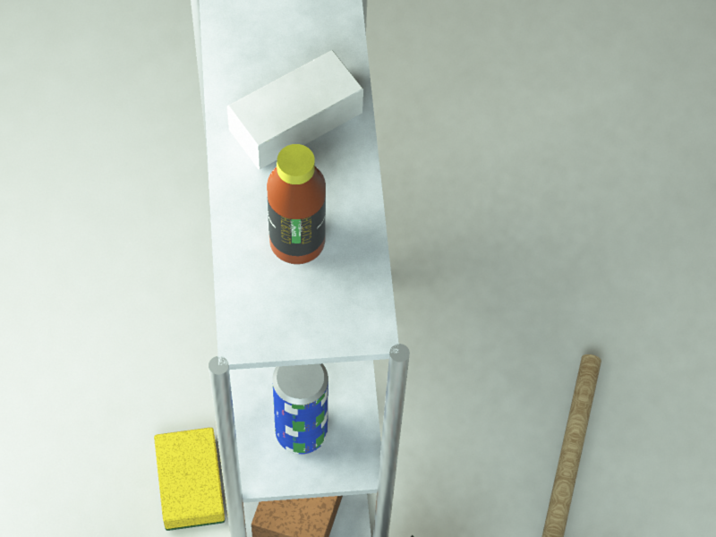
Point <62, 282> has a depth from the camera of 2.2 m.
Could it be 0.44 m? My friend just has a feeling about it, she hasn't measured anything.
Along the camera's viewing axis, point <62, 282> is 2.2 m out.
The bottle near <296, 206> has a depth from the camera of 1.4 m.
